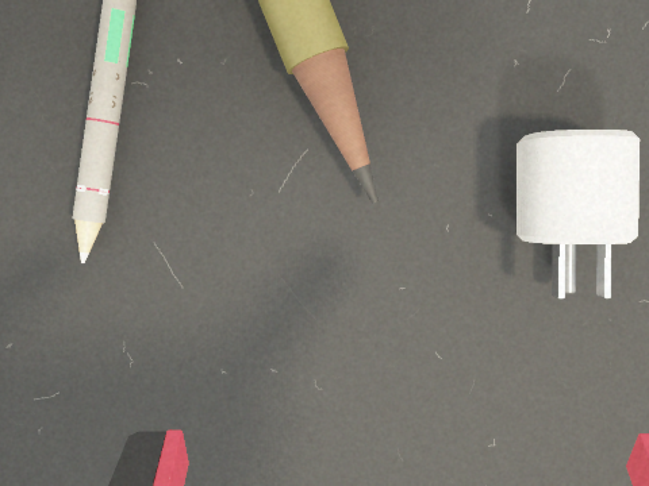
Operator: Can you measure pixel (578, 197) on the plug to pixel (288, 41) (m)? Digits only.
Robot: 0.089
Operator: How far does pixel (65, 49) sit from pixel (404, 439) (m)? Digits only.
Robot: 0.155
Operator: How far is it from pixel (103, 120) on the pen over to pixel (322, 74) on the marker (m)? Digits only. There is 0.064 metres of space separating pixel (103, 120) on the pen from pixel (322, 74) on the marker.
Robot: 0.064
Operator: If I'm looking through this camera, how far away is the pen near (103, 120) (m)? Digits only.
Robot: 0.209
